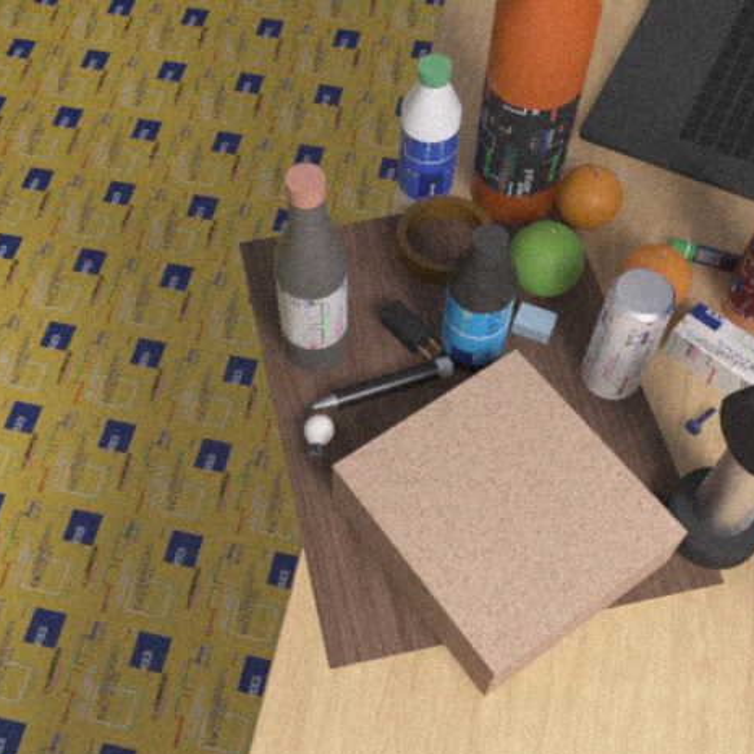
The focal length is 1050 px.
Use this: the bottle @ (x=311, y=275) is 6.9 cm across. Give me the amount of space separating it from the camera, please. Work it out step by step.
Real span ~ 6.9 cm, as given
Edge pixels: (276, 268), (345, 266)
Apparent span = sqrt((345 - 276)**2 + (268 - 266)**2) = 69 px
Depth = focal length * real span / apparent span = 1050 * 6.9 / 69 = 105.0 cm
